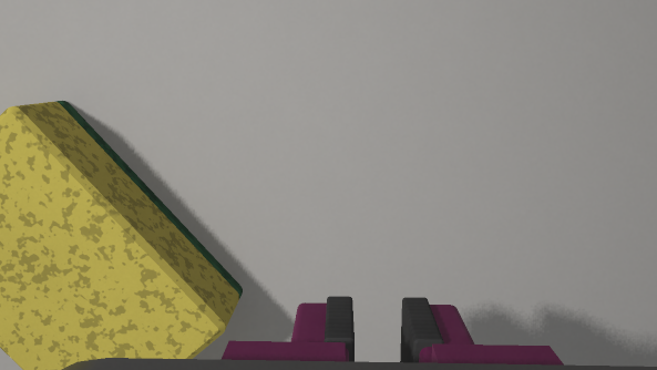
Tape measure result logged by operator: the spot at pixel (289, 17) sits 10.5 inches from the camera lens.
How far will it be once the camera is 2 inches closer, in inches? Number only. 8.5
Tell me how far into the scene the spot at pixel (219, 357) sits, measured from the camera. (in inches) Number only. 11.8
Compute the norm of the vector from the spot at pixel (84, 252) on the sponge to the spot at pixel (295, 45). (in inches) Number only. 5
